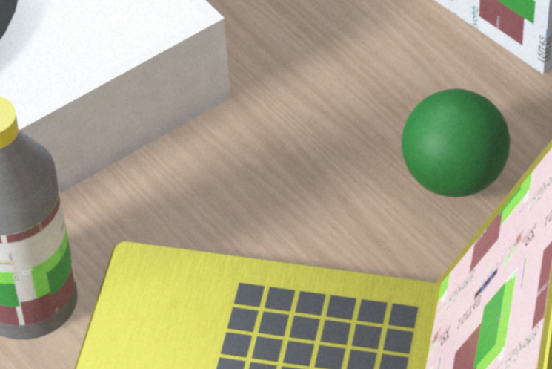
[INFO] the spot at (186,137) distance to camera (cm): 137.4
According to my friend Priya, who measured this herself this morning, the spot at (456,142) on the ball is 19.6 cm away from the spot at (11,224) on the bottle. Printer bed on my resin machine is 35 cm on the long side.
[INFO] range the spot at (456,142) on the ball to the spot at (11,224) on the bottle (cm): 19.6
